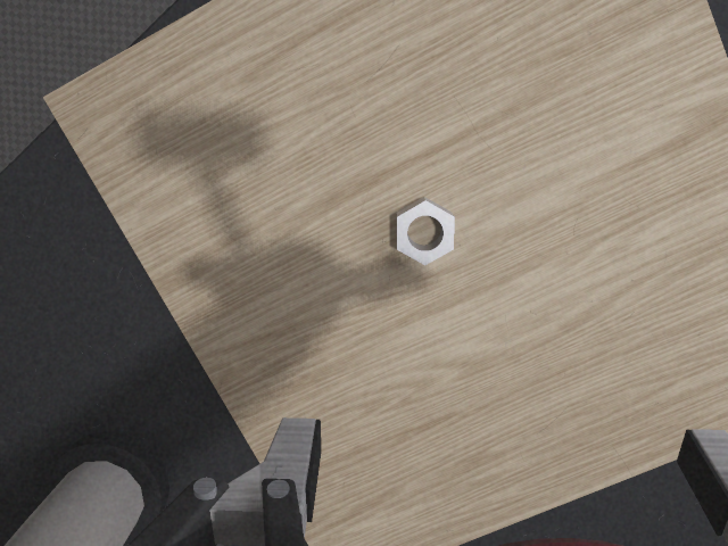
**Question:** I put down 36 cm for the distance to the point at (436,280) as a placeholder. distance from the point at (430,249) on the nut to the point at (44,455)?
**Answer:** 35 cm

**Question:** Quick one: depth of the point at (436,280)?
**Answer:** 45.8 cm

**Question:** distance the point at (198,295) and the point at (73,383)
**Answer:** 12.7 cm

